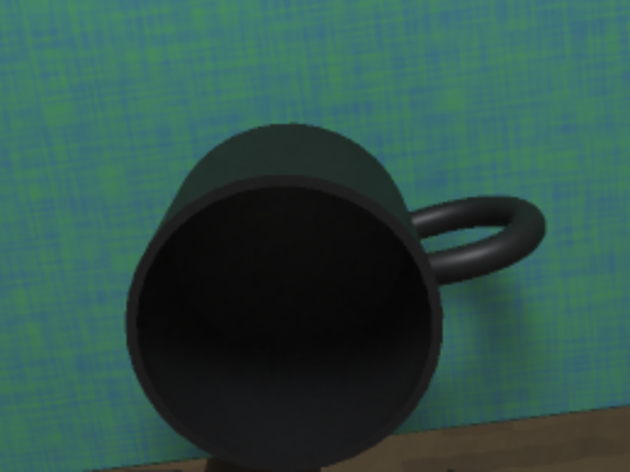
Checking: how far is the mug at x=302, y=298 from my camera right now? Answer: 32.5 centimetres
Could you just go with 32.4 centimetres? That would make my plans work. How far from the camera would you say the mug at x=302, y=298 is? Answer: 32.5 centimetres
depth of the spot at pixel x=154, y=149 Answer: 31.4 centimetres
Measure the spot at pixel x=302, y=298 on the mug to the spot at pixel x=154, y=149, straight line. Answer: 7.2 centimetres
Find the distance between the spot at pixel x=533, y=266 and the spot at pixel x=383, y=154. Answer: 6.7 centimetres
